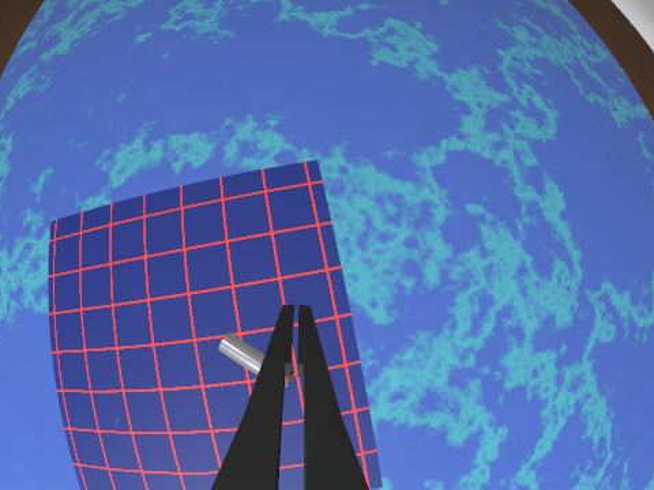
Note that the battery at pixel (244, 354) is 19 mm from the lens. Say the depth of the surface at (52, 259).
21 cm.

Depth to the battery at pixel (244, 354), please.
It looks closer to 19 cm, so I'd double-check that 19 mm.

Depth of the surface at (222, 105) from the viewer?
25.7 cm.

